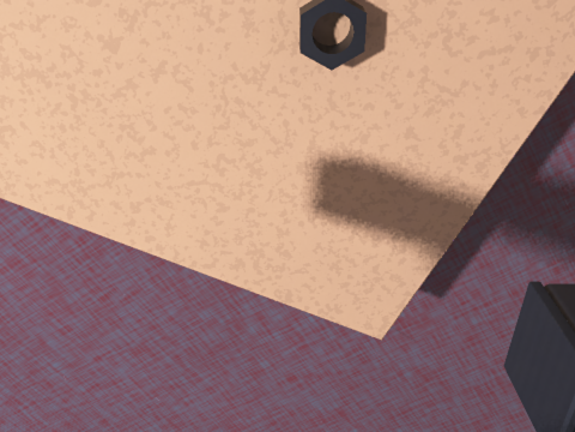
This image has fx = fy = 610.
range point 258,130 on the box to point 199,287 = 12 cm.
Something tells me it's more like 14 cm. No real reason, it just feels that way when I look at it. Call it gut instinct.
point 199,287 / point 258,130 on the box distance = 12 cm.
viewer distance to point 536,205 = 28 cm.
